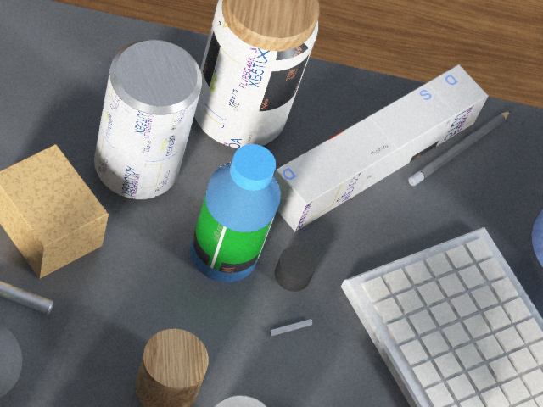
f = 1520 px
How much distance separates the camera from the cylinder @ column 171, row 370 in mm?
1041 mm
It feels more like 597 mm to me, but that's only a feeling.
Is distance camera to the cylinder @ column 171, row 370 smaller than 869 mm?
Nope
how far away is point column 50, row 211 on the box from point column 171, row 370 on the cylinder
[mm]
148 mm
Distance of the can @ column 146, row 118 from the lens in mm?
1068 mm
